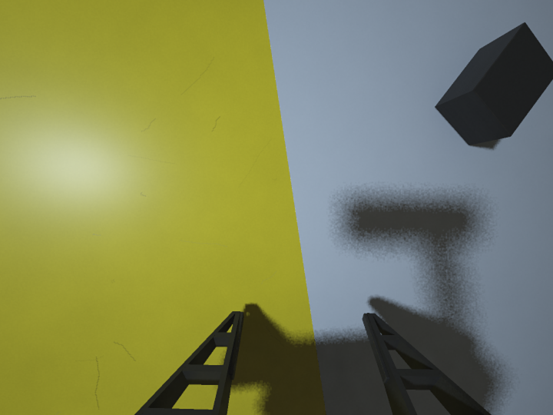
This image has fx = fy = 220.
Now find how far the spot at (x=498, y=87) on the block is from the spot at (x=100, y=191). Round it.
around 8 inches
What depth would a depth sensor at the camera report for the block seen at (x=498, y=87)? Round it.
around 4 inches
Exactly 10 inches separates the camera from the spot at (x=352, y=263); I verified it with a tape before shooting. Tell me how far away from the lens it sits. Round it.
10 inches
